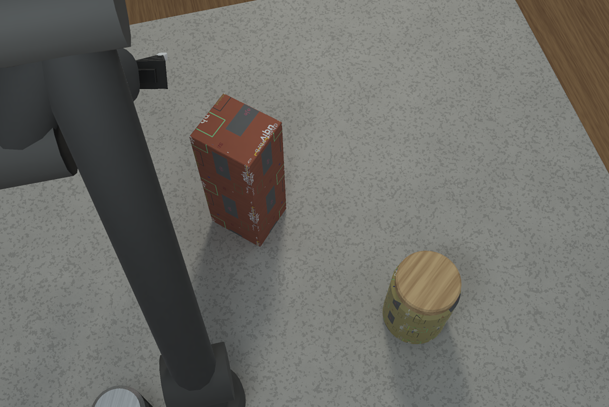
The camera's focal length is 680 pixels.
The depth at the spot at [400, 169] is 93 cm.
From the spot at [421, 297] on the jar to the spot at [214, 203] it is 27.9 cm.
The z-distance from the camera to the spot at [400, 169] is 93 cm.
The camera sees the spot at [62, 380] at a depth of 79.9 cm.
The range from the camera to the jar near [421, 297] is 72.2 cm.
